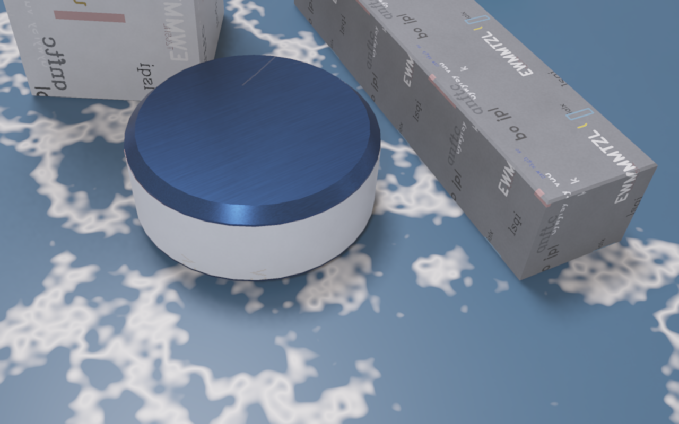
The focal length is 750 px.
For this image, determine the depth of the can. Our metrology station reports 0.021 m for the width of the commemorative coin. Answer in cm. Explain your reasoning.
True size: about 7.9 cm
Endpoints: (128, 168), (377, 168)
Apparent size = 377 - 128 = 249 px
Depth = focal length * true size / apparent size = 750 * 7.9 / 249 = 23.8 cm
